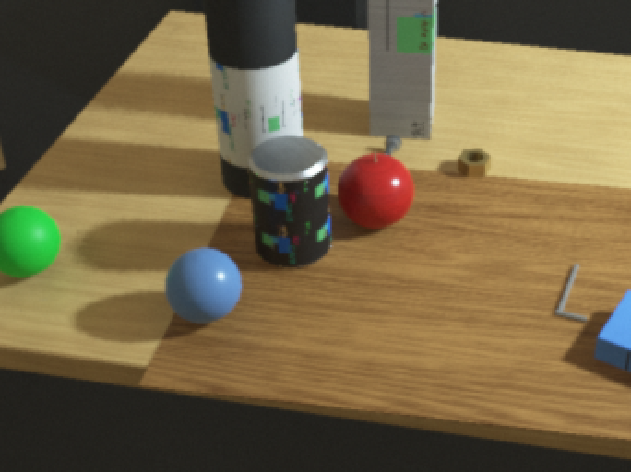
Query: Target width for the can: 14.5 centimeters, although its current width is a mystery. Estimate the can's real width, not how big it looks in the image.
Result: 7.2 centimeters
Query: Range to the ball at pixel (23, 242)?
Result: 95.3 centimeters
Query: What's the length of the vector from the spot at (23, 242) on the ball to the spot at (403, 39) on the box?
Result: 43.9 centimeters
